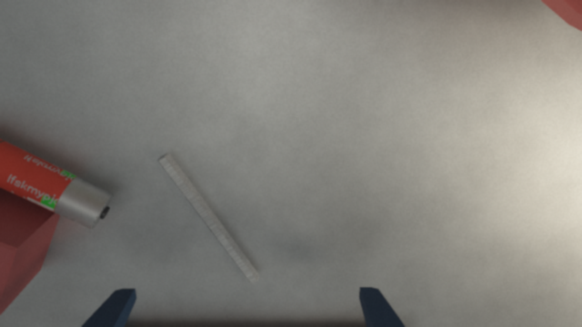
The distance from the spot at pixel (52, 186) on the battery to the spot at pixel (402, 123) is 12.4 centimetres.
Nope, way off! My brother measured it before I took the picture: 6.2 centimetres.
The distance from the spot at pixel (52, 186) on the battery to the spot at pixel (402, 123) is 6.2 centimetres.
